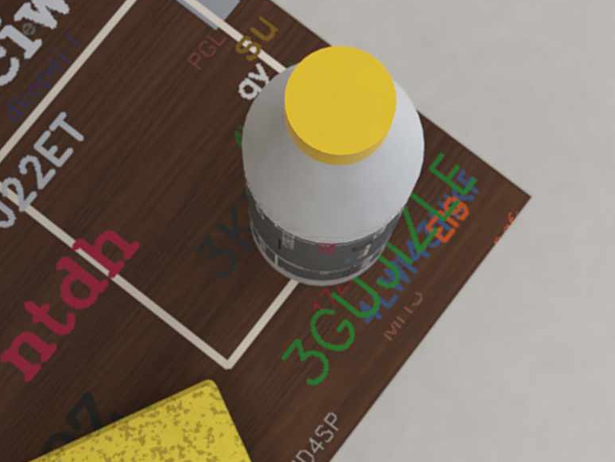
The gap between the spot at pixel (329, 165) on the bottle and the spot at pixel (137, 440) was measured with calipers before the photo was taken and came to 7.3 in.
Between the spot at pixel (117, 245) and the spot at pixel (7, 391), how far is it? 3.2 in
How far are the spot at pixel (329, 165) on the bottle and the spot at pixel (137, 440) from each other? 7.3 in
